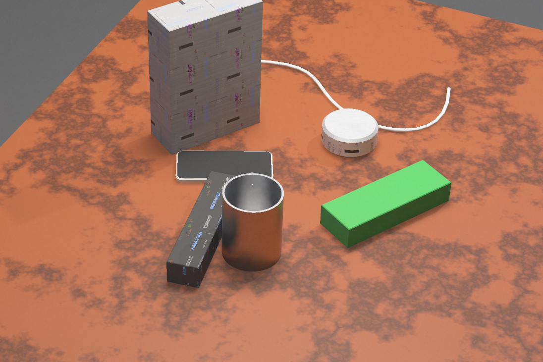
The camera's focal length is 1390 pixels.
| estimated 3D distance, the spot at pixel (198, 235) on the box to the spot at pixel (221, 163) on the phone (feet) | 0.6 |
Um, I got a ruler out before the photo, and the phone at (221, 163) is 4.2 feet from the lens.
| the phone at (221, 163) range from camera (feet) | 4.2 |
